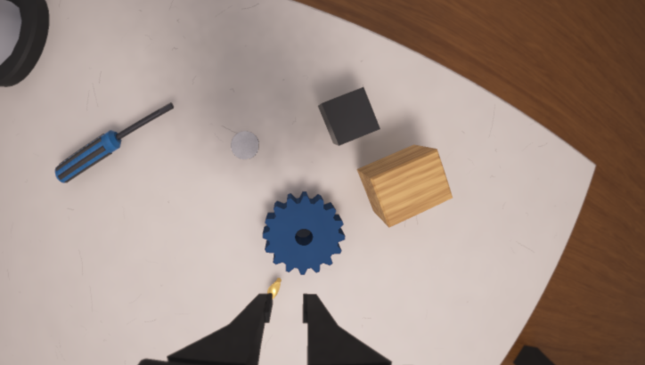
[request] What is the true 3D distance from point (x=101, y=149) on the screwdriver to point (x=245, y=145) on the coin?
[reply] 10.5 centimetres.
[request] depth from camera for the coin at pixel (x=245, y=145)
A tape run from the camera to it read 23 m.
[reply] About 22.8 centimetres, going by the photo. Is 23 m a typo?
